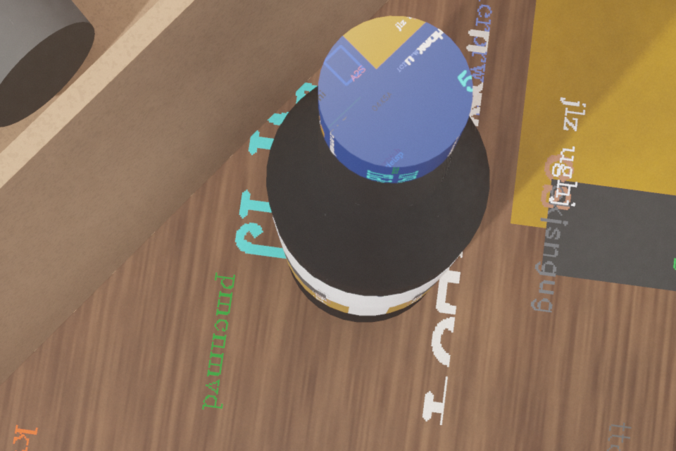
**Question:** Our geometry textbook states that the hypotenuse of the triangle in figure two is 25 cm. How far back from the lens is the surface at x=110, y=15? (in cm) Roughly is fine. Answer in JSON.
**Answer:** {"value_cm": 48}

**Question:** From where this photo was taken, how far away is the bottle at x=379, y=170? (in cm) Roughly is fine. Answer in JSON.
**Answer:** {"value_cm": 24}

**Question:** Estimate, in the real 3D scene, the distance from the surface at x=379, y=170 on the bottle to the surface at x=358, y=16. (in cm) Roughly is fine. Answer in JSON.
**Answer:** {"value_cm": 23}

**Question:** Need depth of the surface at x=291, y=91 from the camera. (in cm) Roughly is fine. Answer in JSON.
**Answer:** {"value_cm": 47}

